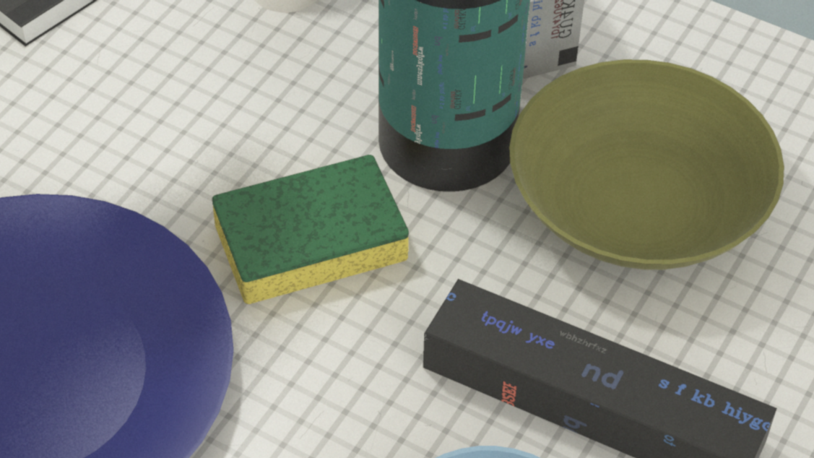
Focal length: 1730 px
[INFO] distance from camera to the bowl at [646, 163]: 108.5 centimetres.
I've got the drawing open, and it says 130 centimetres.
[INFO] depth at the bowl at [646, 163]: 130 centimetres.
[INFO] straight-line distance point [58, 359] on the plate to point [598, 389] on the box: 36.8 centimetres.
